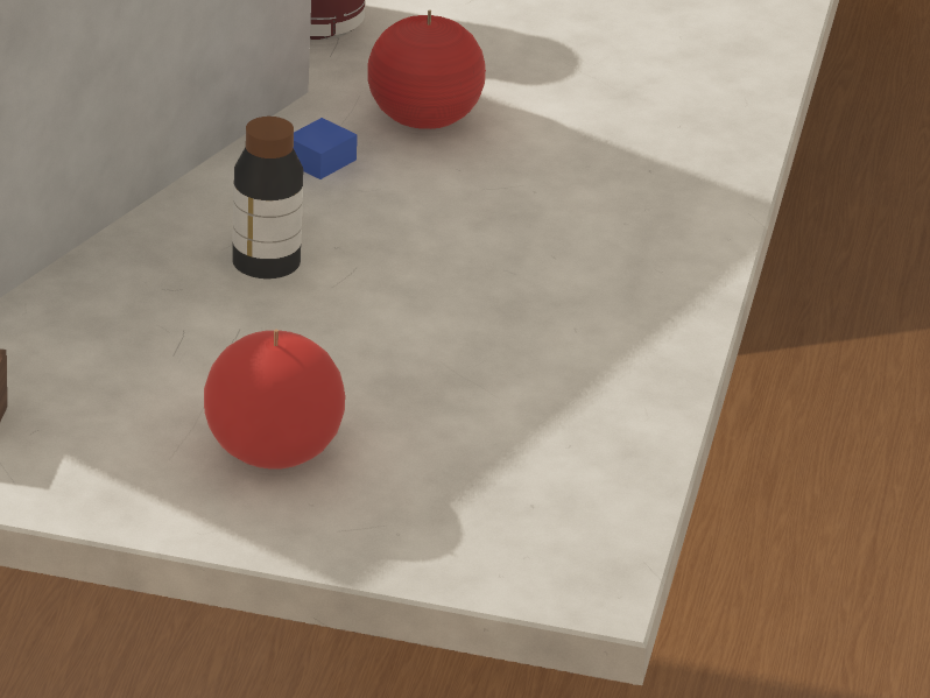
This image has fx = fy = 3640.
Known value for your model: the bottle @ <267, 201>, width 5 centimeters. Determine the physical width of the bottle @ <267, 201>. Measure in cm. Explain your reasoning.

Physical size ≈ 5.0 cm (your figure)
There's nothing to calculate: the width is 5.0 cm.
